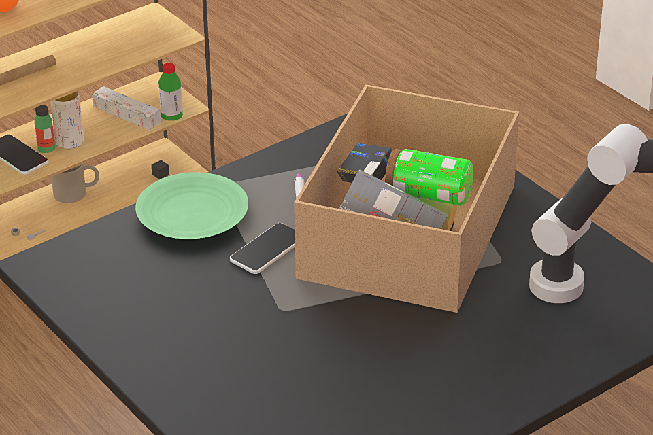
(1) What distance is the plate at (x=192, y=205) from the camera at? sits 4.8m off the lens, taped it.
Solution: The camera sees the plate at (x=192, y=205) at a depth of 4.8m.
